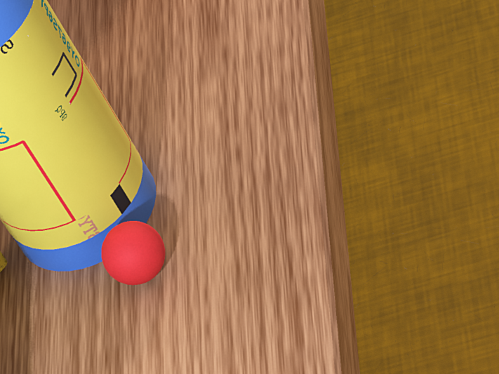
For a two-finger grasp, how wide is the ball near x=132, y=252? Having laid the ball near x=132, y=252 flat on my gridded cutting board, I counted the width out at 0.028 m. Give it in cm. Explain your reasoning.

True size ≈ 2.8 cm (given)
There's nothing to calculate: the width is 2.8 cm.
